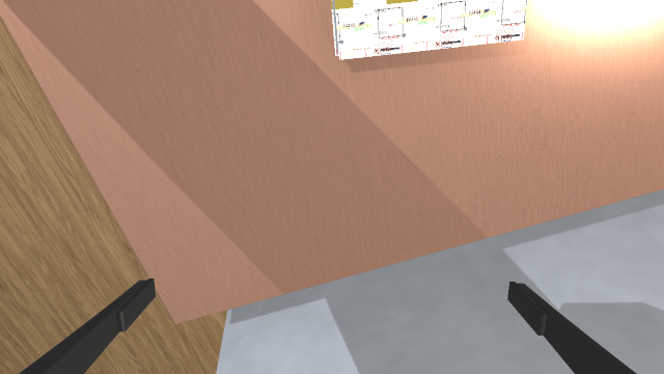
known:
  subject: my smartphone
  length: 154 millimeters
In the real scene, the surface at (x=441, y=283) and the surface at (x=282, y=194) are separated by 347 millimeters, point to point.
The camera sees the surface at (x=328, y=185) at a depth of 431 millimeters.
